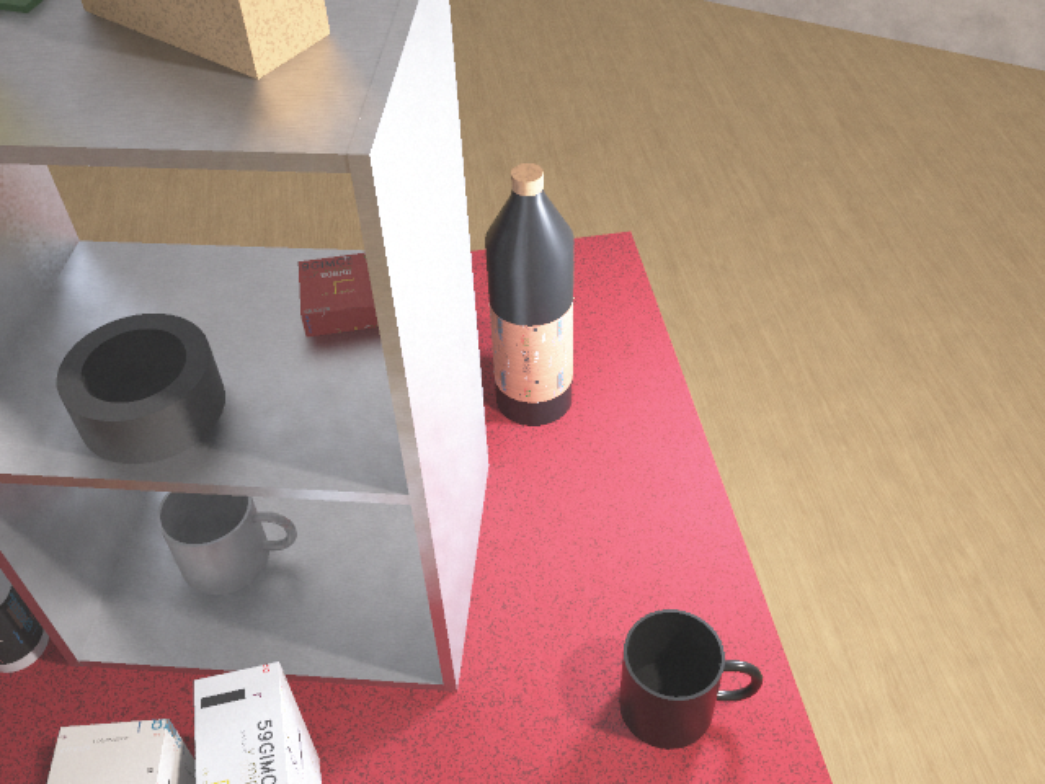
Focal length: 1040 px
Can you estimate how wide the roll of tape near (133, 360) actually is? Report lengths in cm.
10.6 cm
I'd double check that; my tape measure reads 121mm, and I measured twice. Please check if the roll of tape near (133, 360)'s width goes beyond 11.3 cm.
yes
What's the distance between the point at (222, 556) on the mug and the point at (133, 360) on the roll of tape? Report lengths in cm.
28.1 cm
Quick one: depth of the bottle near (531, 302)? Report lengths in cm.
118.2 cm
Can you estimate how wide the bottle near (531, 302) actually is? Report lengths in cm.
9.6 cm
